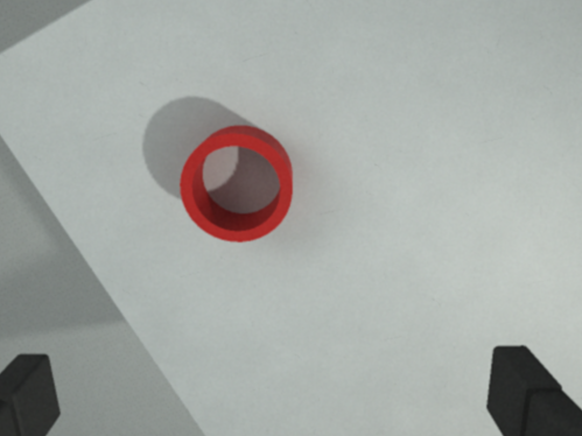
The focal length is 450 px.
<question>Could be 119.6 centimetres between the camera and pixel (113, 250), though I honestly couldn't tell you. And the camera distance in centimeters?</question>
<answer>45.7 centimetres</answer>
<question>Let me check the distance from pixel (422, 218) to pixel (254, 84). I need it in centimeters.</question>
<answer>20.5 centimetres</answer>
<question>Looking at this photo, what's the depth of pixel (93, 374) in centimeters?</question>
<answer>156.6 centimetres</answer>
